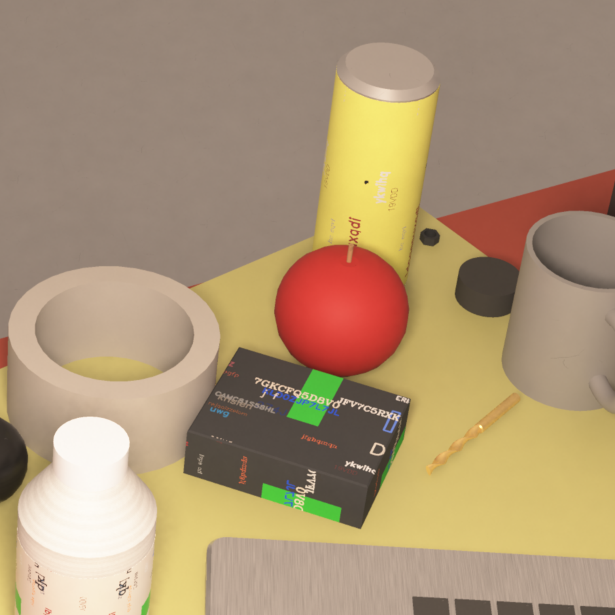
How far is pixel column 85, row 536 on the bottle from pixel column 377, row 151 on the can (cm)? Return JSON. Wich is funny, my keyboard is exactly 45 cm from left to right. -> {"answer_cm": 30.5}
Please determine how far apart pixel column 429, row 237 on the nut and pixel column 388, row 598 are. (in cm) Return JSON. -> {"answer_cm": 29.6}
